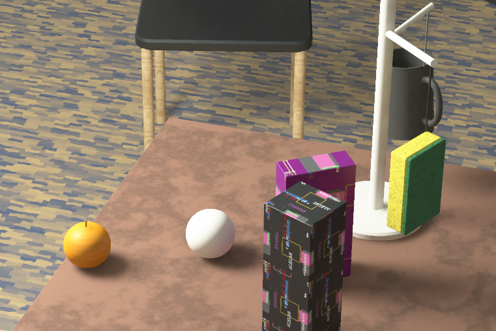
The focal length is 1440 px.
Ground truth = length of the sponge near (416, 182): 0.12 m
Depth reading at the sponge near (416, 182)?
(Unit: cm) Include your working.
True span ≈ 12.0 cm (your figure)
Endpoints: (411, 231), (419, 135)
Span in the image = √((419 − 411)² + (231 − 135)²) = 96 px
Depth = focal length × true span / span in the image = 1440 × 12.0 / 96 = 180.0 cm
